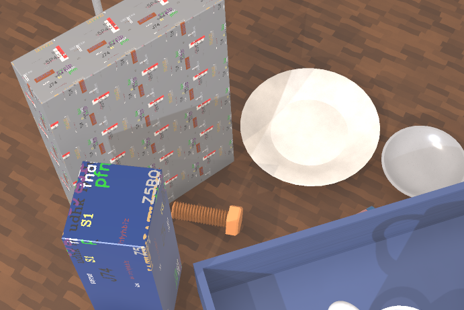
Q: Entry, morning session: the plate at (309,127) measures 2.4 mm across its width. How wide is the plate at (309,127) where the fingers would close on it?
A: That 2.4 mm doesn't fit this picture. I'd estimate 164 mm.
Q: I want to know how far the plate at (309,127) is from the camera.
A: 1022 mm
